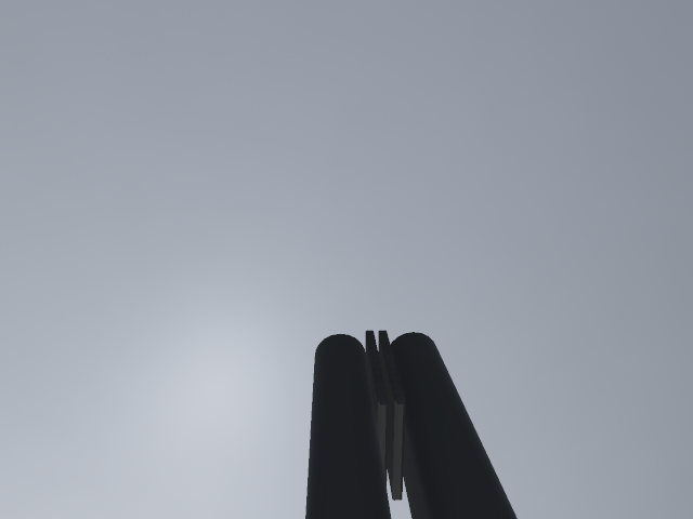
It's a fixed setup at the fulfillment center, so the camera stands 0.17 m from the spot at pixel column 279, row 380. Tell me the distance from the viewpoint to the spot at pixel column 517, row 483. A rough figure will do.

About 0.19 m.

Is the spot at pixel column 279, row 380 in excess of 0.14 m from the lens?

Yes.

